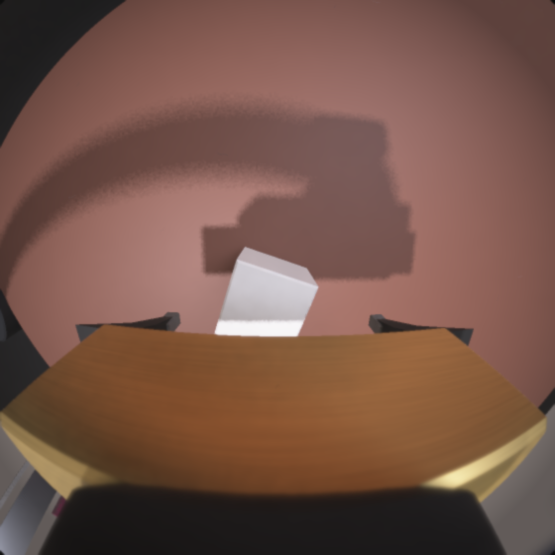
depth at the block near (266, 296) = 14 centimeters
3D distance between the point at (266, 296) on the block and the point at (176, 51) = 22.3 centimeters
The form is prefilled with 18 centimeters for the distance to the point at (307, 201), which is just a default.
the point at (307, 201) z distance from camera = 17.4 centimeters
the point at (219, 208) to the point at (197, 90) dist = 10.3 centimeters
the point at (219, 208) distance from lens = 17.3 centimeters
